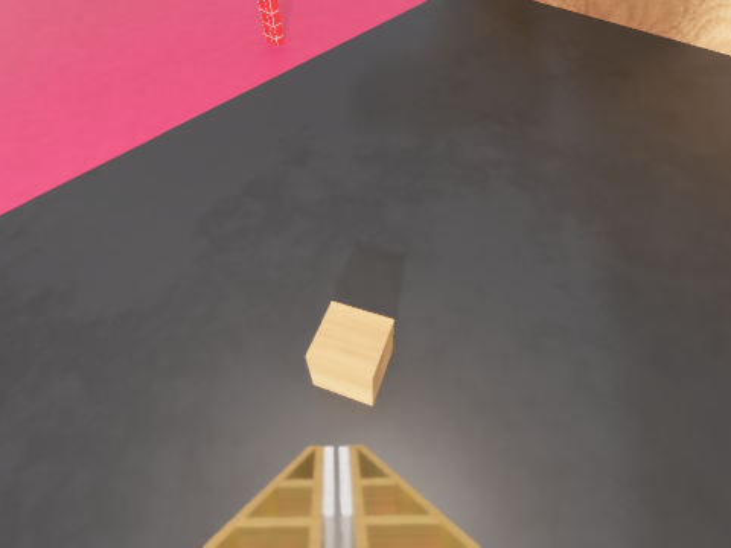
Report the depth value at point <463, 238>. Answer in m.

0.313 m

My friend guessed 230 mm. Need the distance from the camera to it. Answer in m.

0.313 m

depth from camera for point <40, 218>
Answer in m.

0.337 m

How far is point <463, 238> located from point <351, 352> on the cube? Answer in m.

0.136 m

